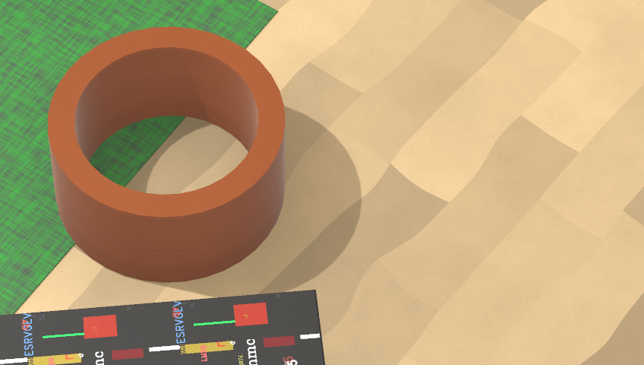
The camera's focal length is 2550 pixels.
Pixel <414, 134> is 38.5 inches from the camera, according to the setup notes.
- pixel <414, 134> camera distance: 38.5 inches
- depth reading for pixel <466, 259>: 37.2 inches
